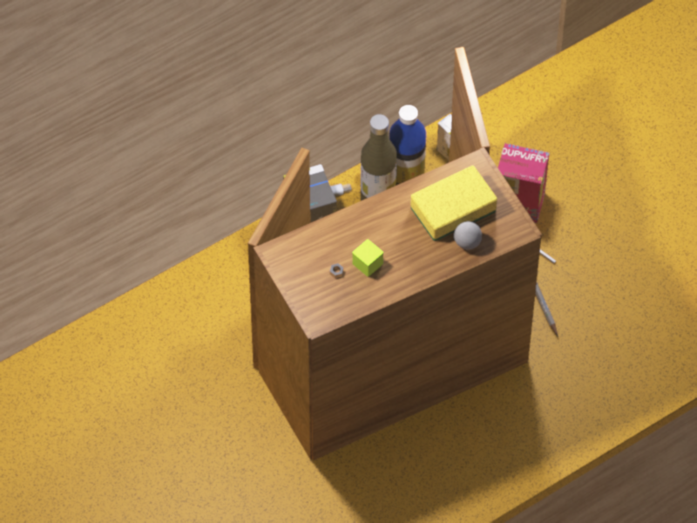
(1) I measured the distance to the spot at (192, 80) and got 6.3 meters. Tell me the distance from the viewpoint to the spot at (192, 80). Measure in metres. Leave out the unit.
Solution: 6.3
